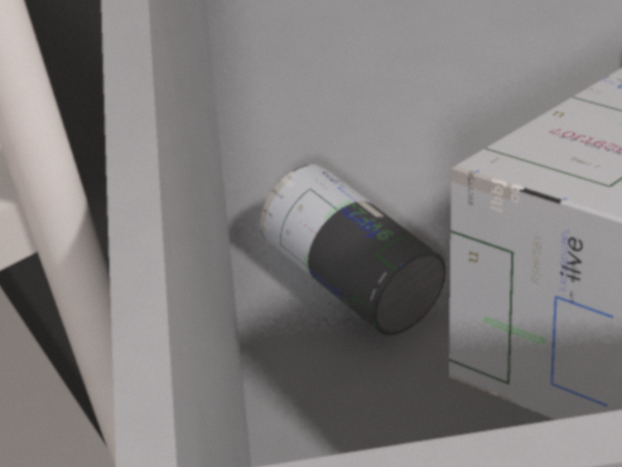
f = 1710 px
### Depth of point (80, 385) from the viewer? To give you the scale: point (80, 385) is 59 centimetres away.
59 centimetres

